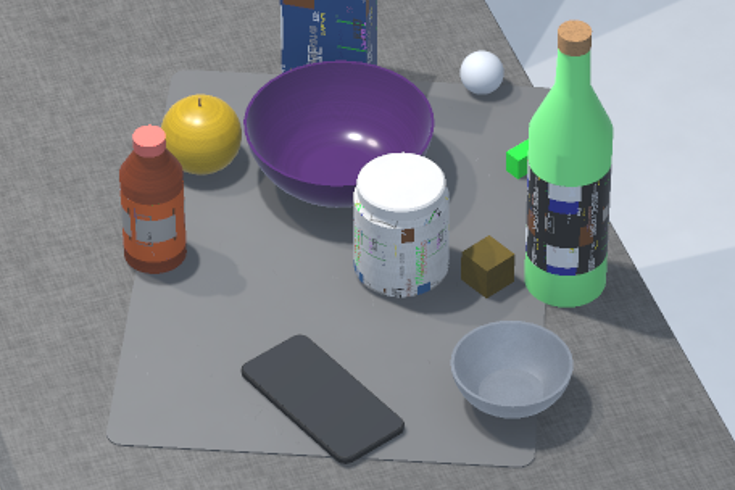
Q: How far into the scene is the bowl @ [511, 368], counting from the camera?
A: 11.9 ft
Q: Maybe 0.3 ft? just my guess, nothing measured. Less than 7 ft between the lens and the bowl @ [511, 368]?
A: No
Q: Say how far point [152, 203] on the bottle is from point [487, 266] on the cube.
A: 1 ft
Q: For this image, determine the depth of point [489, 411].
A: 11.7 ft
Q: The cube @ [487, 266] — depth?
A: 12.1 ft
